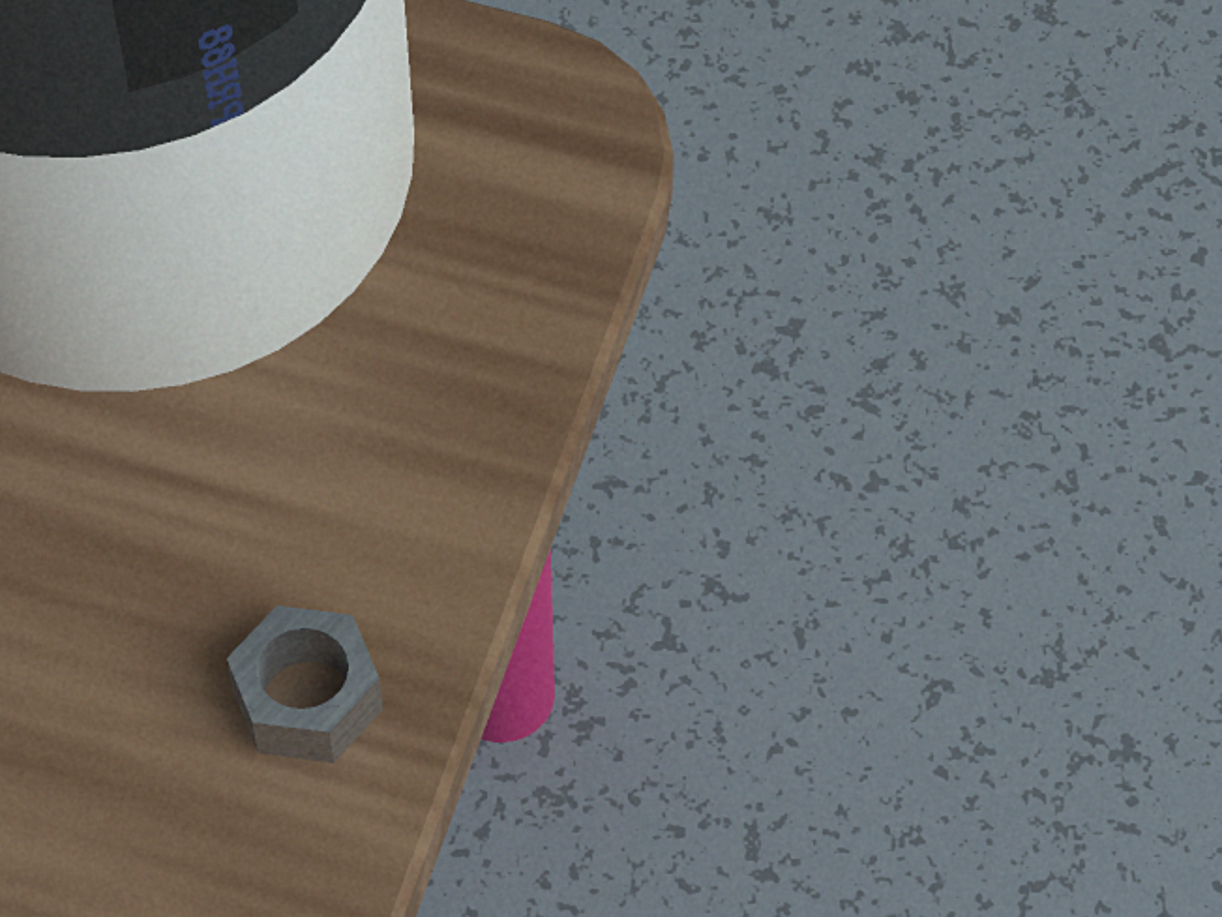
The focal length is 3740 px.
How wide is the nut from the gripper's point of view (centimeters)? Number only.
1.3

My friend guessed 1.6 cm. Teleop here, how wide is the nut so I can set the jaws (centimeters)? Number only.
1.3

